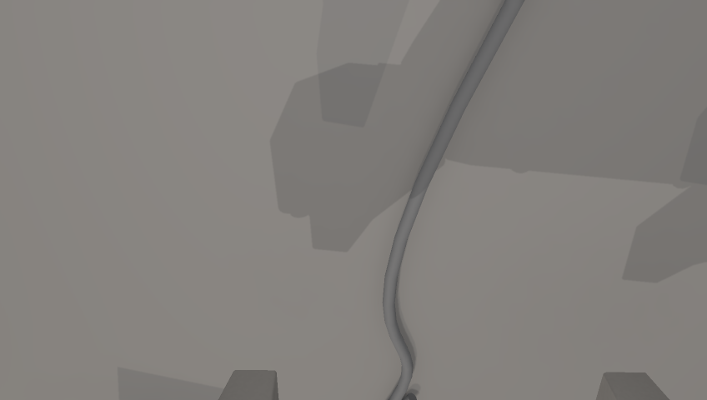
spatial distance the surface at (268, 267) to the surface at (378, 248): 3.1cm.
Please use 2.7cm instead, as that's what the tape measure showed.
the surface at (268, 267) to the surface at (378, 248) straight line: 2.7cm.
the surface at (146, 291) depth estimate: 14.1cm.
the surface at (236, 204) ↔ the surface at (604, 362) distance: 9.8cm.
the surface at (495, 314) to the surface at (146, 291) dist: 8.6cm.
